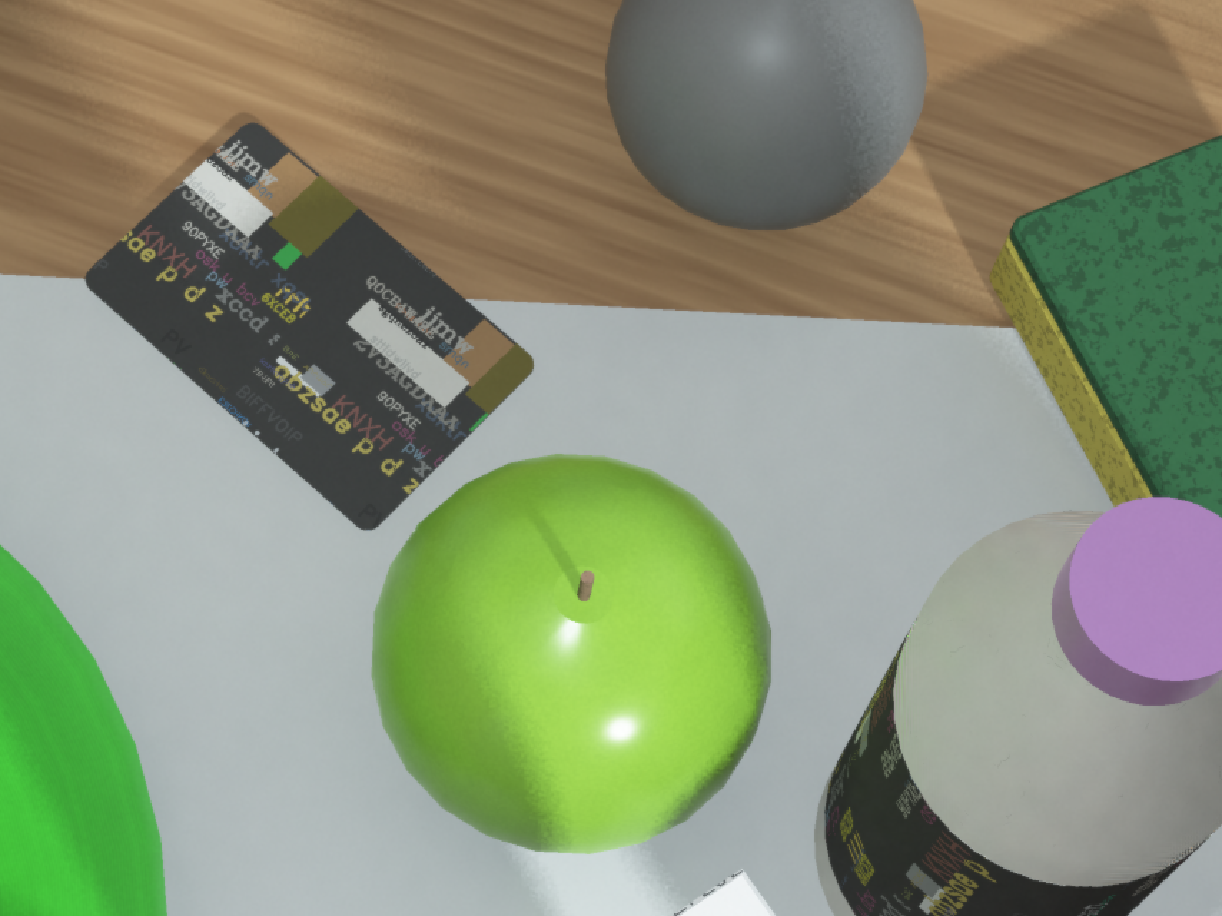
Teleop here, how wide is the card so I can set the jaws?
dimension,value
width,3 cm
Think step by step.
Actual span = 3.0 cm (from the question)
No estimate is needed, so the answer is 3.0 cm.
